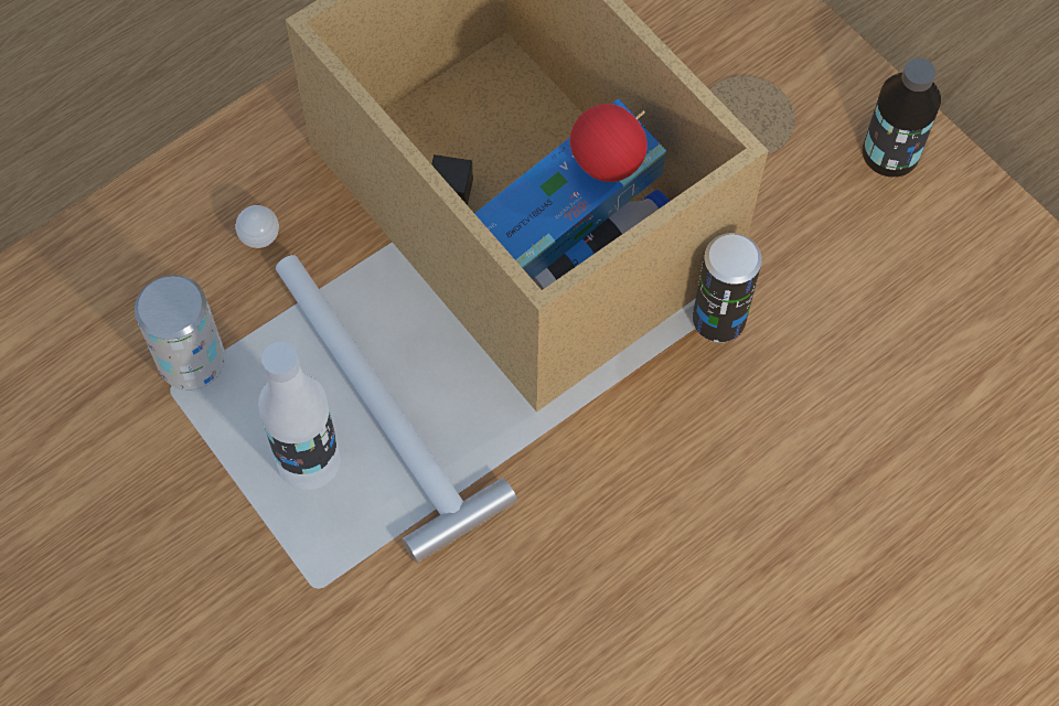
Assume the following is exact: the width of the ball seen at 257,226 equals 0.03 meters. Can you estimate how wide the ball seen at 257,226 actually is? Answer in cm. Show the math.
Actual size ≈ 3.0 cm (from the question)
Answer: 3.0 cm
